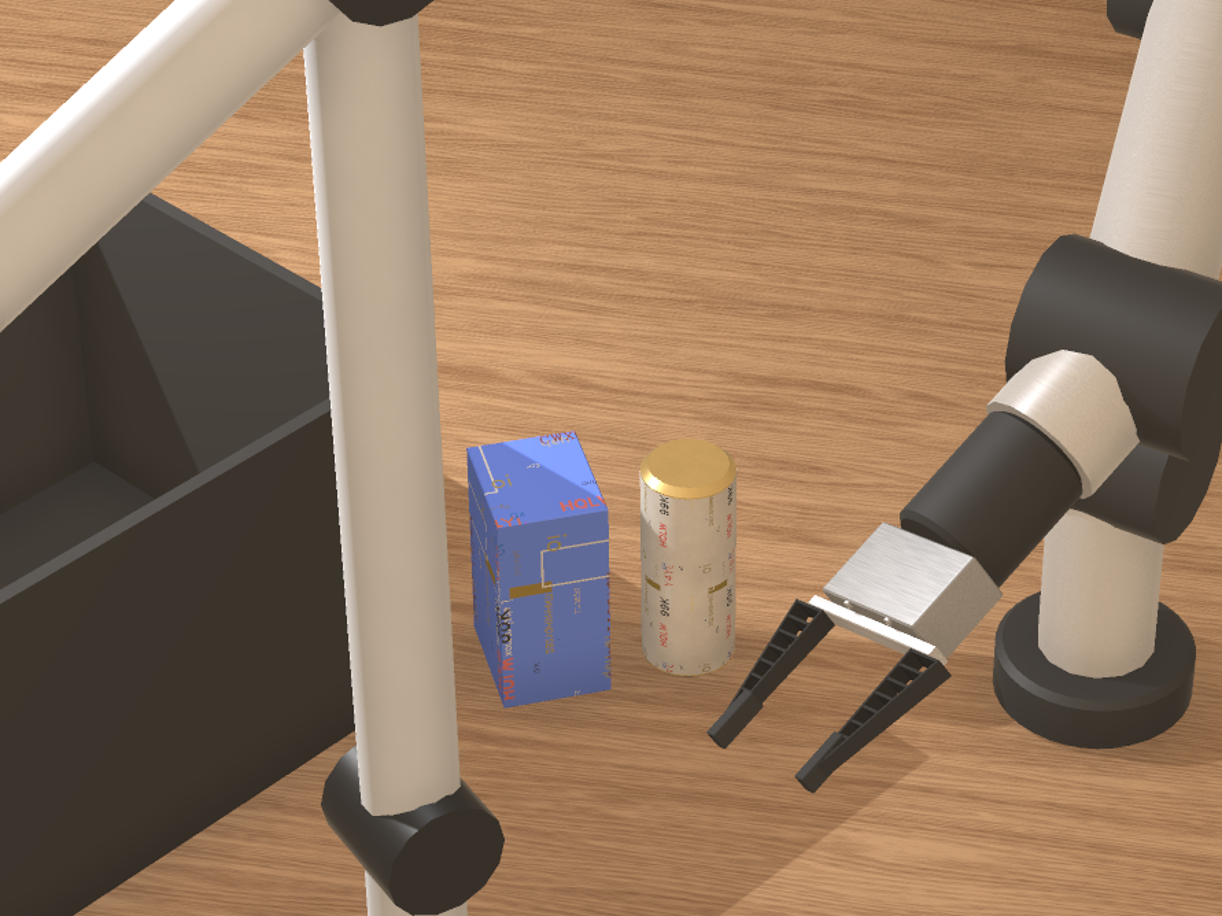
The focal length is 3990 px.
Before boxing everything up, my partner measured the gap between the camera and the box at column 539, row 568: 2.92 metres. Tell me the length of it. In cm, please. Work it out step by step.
Distance = 292.0 cm (from the question)
Endpoints: (535, 438), (546, 700)
Size in pixels = sqrt((546 - 535)**2 + (700 - 438)**2) = 262 px
Real size = distance * size in pixels / focal length = 292.0 * 262 / 3990 = 19.2 cm
